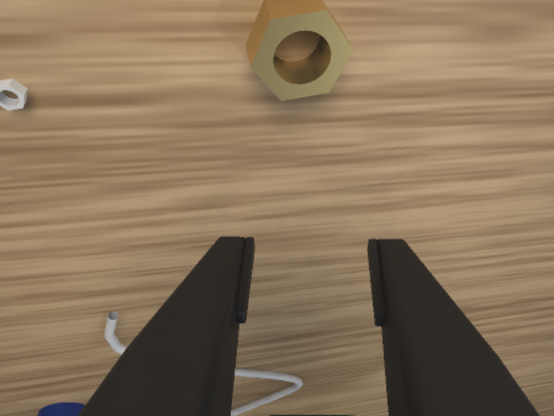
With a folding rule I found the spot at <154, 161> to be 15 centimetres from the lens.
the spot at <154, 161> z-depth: 15 centimetres
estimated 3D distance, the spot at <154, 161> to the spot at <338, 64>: 6.9 centimetres
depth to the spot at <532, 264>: 24.2 centimetres
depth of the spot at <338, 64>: 11.9 centimetres
